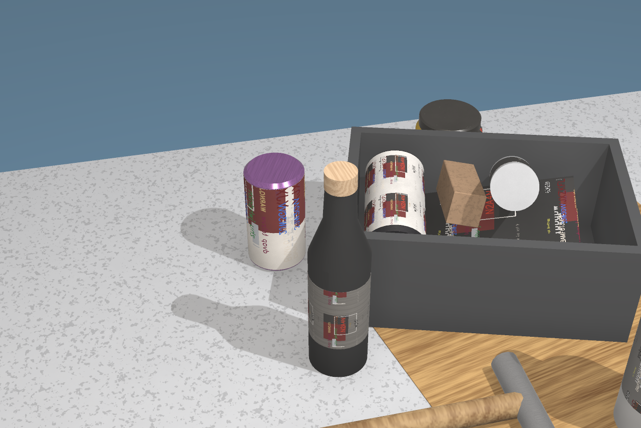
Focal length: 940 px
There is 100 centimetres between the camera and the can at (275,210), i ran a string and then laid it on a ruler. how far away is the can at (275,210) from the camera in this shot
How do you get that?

Depth ≈ 100.0 cm (given)
Answer: 100.0 cm
